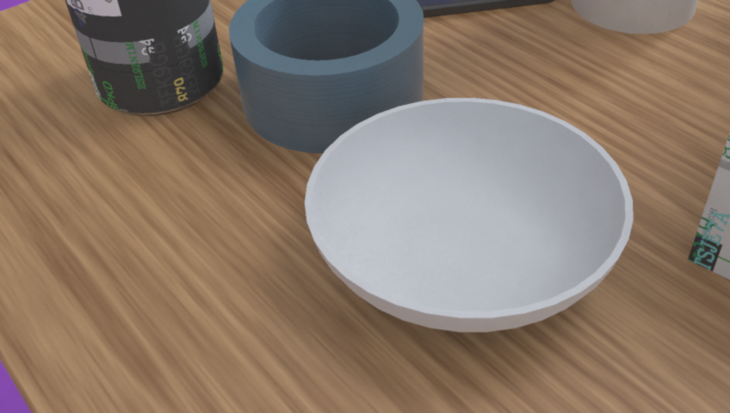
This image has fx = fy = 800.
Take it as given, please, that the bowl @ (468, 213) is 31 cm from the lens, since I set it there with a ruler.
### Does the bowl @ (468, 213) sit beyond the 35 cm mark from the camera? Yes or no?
no

